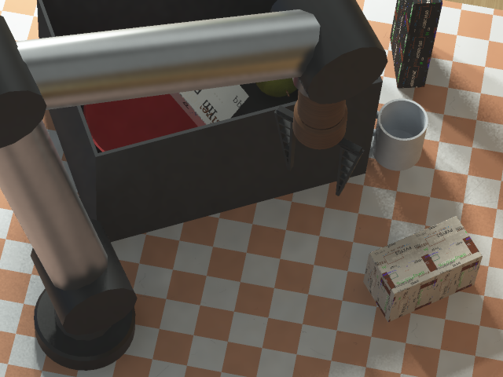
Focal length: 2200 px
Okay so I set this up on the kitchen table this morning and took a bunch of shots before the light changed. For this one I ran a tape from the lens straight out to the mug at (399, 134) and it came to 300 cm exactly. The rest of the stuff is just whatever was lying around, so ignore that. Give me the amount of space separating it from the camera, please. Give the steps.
Distance from the camera = 300.0 cm (your figure)
Answer: 300.0 cm
